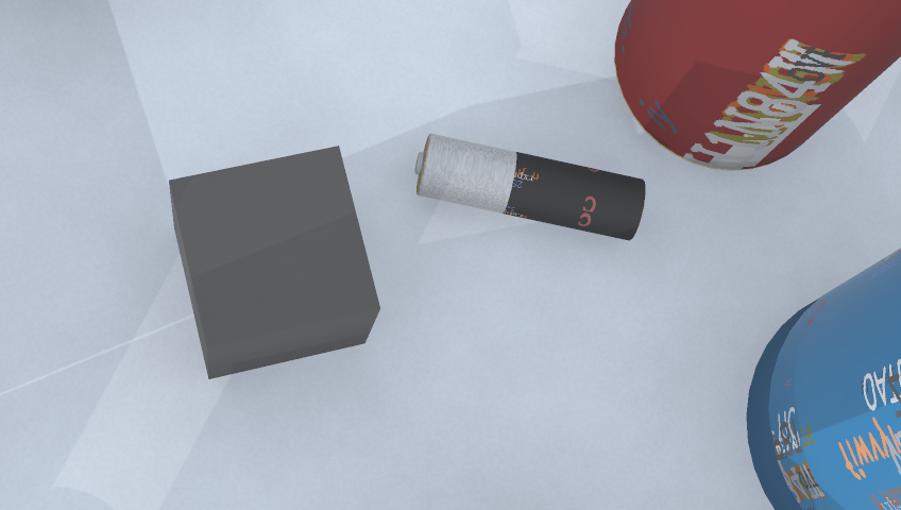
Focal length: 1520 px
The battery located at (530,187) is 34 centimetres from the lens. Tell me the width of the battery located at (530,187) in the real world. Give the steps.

Distance from the camera = 34.0 cm, as given
Opposite edges: (523, 217), (536, 156)
Span in pixels = √((536 - 523)² + (217 - 156)²) = 62 px
Physical span = distance from the camera × span in pixels / focal length = 34.0 × 62 / 1520 = 1.4 cm
